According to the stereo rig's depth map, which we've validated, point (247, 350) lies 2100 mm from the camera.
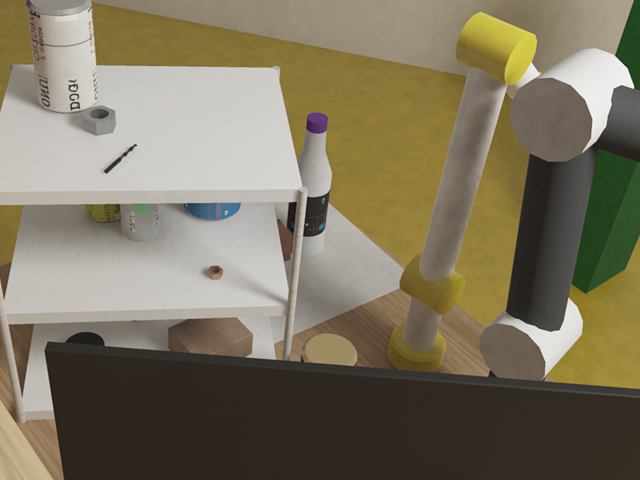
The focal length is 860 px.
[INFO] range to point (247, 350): 2100 mm.
